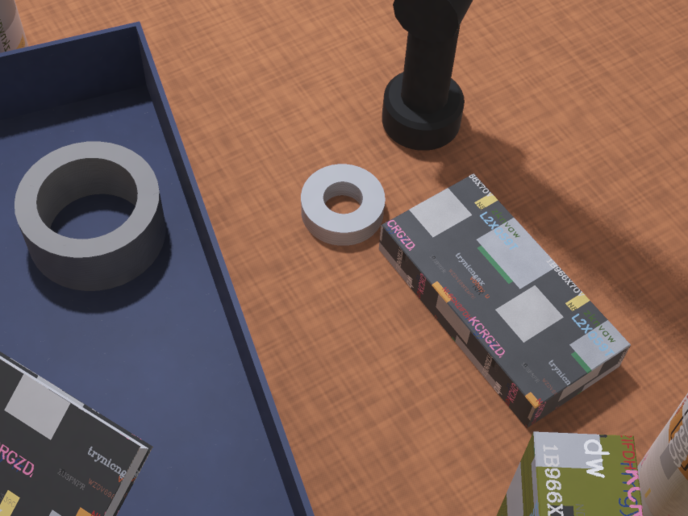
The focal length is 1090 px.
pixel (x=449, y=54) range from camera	850 mm
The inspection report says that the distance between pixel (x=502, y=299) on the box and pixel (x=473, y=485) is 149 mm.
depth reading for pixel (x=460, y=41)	1074 mm
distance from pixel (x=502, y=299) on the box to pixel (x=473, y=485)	149 mm
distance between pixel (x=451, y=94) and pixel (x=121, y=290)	342 mm
